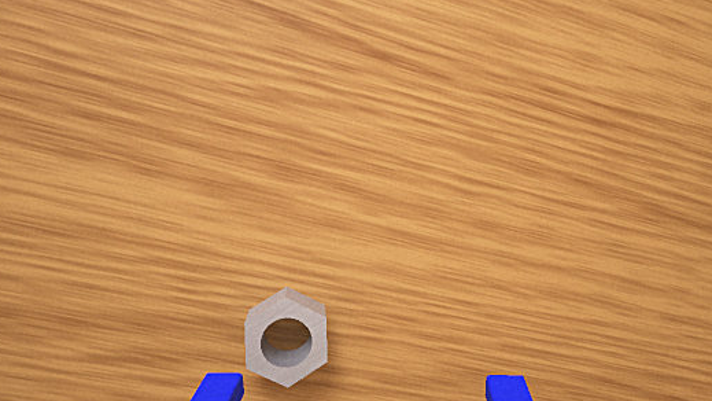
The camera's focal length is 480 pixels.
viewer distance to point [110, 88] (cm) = 19.8
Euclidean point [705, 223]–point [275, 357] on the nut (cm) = 21.6
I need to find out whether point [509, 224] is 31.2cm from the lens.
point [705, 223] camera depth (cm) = 23.1
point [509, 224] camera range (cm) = 22
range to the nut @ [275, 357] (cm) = 20.4
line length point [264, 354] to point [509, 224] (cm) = 12.1
